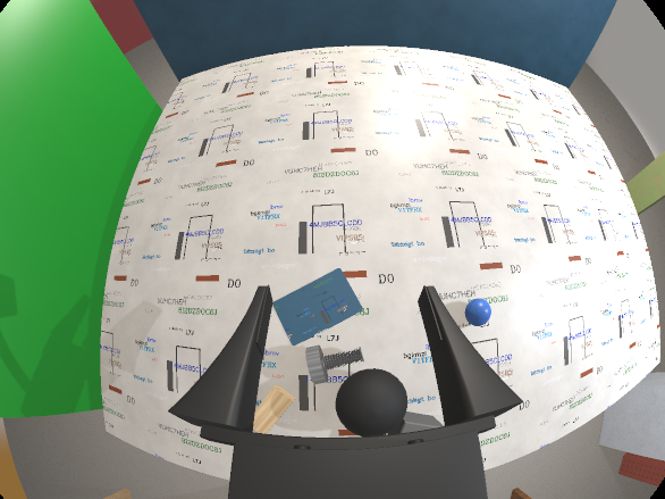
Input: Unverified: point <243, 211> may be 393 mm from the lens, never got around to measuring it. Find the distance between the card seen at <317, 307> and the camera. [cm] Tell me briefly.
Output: Looks like 26.6 cm.
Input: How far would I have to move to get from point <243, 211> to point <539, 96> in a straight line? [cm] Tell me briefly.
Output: My estimate is 70.3 cm.
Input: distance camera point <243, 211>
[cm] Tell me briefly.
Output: It's roughly 31.2 cm from the lens.
